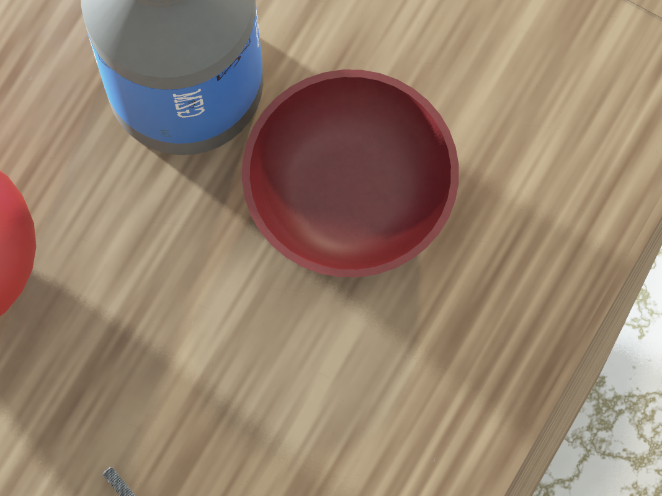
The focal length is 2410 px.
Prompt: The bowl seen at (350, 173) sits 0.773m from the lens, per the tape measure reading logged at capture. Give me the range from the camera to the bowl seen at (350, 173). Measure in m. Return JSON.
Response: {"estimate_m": 0.773}

